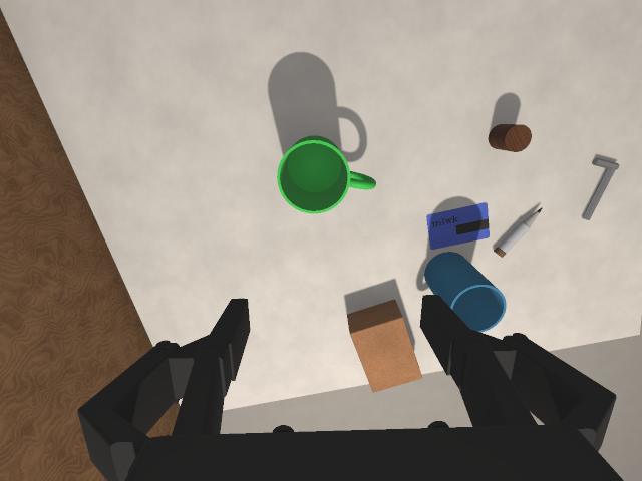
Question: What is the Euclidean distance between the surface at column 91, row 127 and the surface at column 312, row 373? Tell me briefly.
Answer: I get 485 mm.

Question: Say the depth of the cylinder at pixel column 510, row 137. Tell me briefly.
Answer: The depth is 419 mm.

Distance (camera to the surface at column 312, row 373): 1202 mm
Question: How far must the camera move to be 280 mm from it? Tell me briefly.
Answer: It works out to 922 mm.

